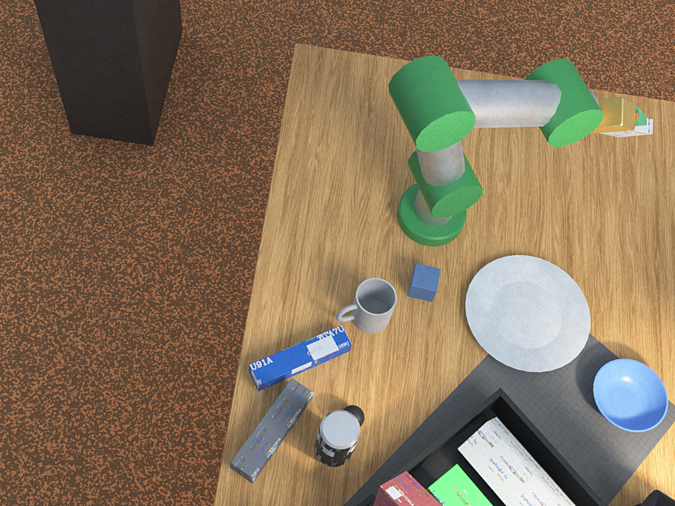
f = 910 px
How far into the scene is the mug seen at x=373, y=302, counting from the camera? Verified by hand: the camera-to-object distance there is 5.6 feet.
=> From what you told me, 5.6 feet.
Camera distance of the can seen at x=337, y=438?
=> 4.8 feet from the camera.
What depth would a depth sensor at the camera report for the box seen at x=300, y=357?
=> 5.3 feet from the camera.
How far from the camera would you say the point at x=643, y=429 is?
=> Depth: 5.3 feet.
